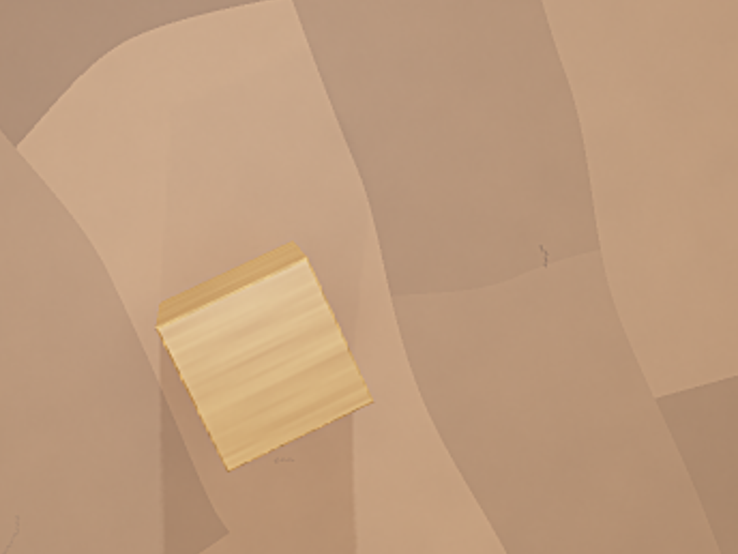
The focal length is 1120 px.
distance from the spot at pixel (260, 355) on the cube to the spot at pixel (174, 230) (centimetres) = 3.1
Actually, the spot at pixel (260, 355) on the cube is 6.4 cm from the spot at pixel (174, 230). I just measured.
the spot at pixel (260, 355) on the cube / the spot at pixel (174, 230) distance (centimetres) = 6.4
